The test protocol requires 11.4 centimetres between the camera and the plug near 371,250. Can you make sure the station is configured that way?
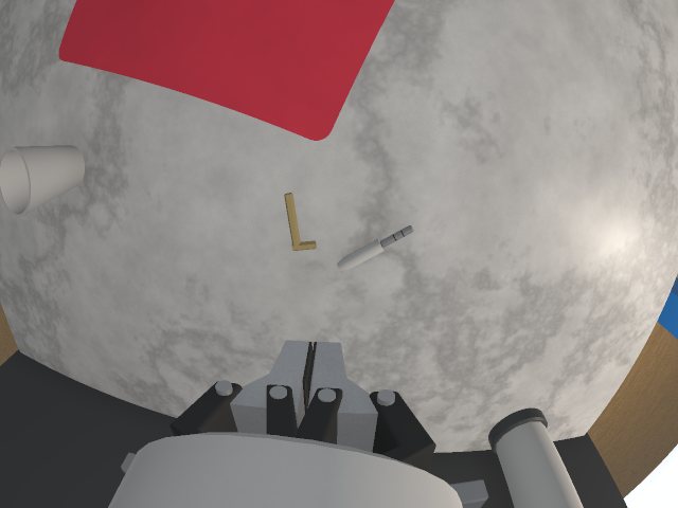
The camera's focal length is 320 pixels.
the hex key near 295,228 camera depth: 26.7 centimetres
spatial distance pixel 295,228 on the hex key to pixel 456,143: 15.2 centimetres
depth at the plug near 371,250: 26.7 centimetres
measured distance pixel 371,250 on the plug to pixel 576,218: 21.2 centimetres
